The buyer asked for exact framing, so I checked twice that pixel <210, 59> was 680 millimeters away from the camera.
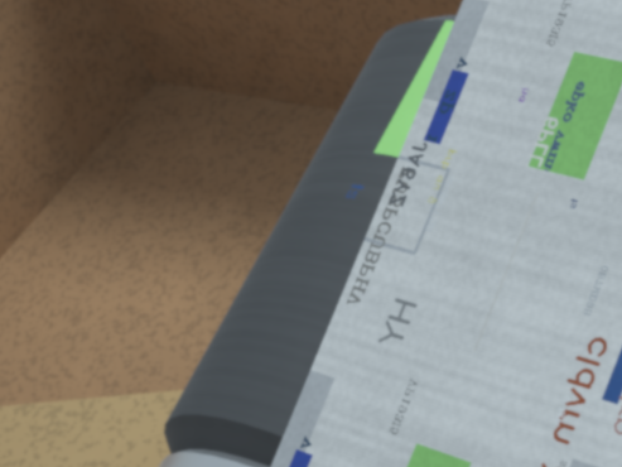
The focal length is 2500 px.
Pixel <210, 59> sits 680 millimeters from the camera.
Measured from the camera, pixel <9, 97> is 669 millimeters away.
